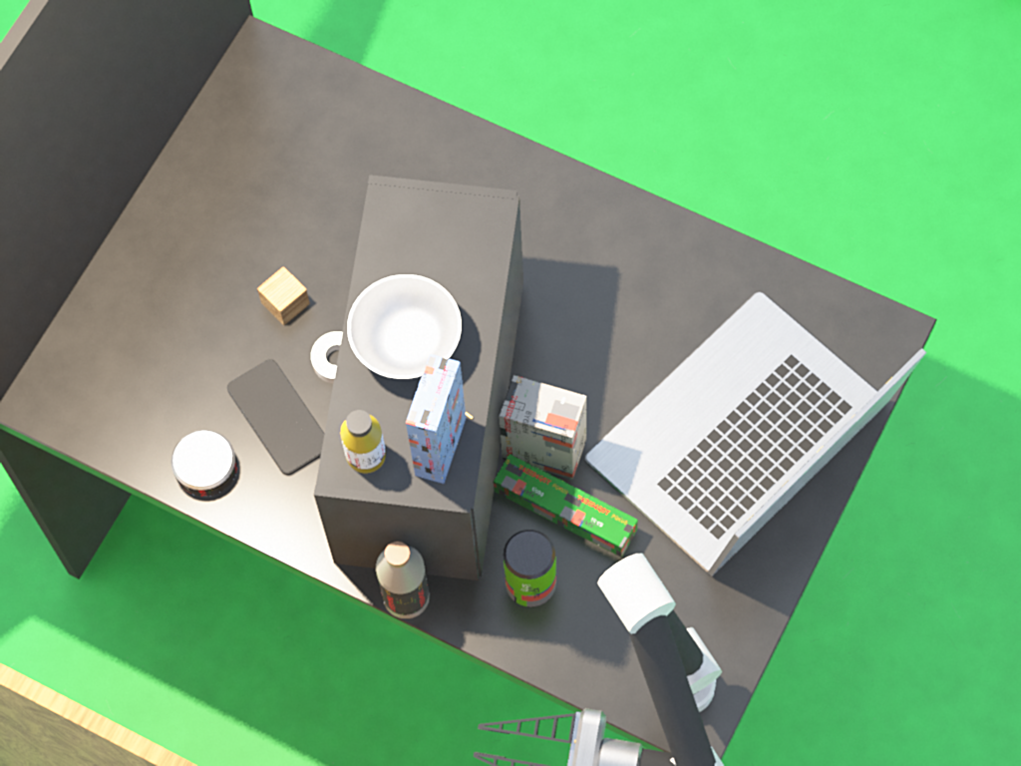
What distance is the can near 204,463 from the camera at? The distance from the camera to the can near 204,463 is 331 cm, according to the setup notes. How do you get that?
Distance from the camera ≈ 331.0 cm (from the question)
So the depth is 331.0 cm.
